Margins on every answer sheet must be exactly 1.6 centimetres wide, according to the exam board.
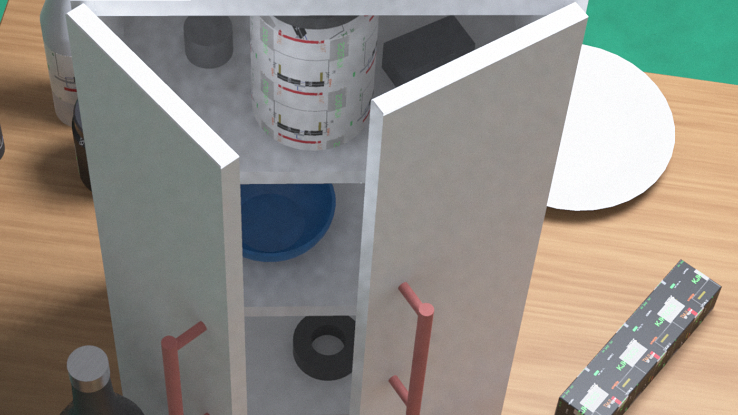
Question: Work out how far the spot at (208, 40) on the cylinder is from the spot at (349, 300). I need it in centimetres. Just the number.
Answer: 26

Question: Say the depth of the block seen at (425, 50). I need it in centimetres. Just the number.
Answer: 133.5

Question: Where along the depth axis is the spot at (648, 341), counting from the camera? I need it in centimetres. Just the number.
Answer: 164.6

